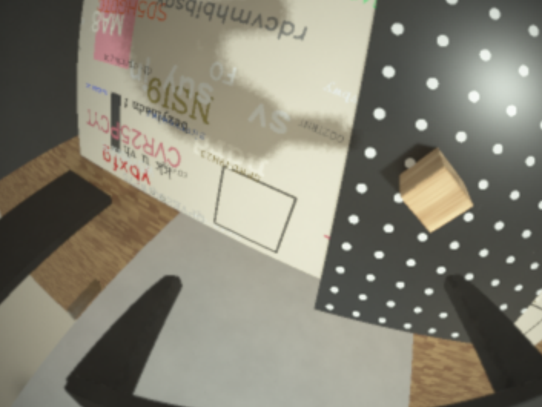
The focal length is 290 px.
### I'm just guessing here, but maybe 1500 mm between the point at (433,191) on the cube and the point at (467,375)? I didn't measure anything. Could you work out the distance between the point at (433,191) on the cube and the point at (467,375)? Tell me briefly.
Roughly 1838 mm.

